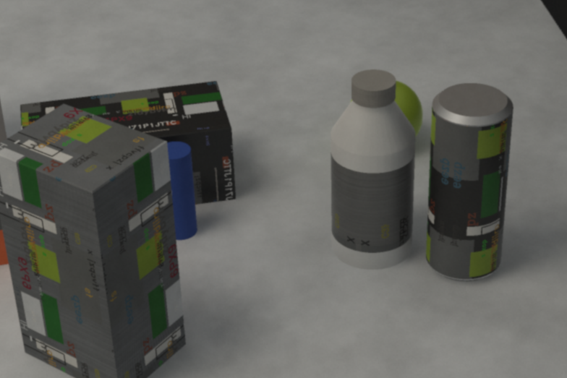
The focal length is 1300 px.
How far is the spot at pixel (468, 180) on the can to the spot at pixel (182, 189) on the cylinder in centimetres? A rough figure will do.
21 centimeters

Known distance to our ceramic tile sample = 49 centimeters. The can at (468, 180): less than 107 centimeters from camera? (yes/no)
Yes

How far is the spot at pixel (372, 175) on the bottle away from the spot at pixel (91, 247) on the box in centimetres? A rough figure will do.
22 centimeters

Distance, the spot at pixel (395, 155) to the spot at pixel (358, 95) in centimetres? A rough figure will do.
5 centimeters

